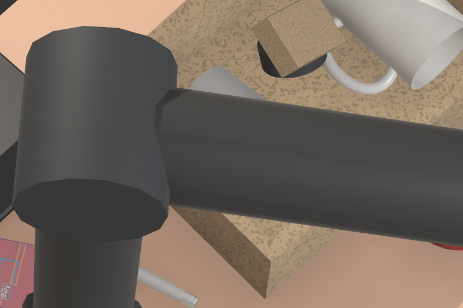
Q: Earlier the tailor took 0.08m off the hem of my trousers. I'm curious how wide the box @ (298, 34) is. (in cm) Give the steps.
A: Distance from the camera ≈ 187.9 cm
Opposite edges: (282, 9), (314, 60)
Apparent size = sqrt((314 - 282)^2 + (60 - 9)^2) = 60 px
Focal length ≈ 2470 px
Real size = distance from the camera * apparent size / focal length = 187.9 * 60 / 2470 = 4.6 cm
